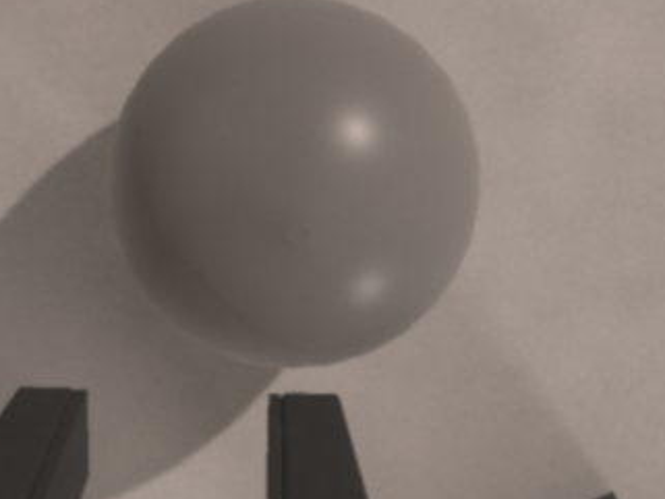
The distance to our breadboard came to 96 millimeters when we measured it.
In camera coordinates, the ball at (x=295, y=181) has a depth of 142 millimeters.
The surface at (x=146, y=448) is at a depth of 213 millimeters.
